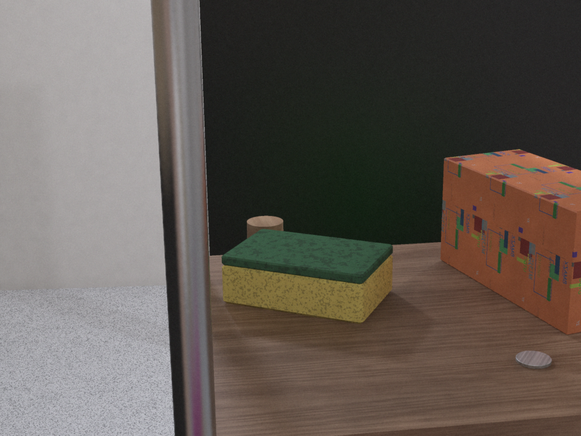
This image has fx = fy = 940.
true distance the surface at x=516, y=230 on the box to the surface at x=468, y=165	6.6 centimeters
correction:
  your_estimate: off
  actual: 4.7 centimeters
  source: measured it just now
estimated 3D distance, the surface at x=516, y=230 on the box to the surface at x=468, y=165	4.7 centimeters
